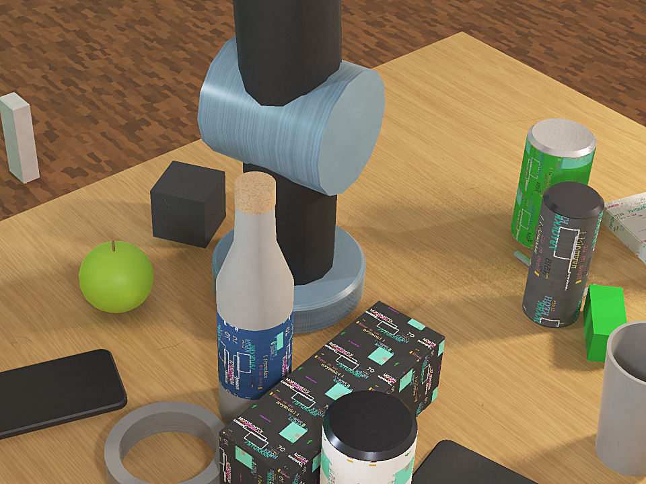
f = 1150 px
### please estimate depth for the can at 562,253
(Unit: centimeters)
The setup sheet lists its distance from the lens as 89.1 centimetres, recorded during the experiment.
89.1 centimeters

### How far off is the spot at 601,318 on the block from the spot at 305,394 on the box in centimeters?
~26.9 centimeters

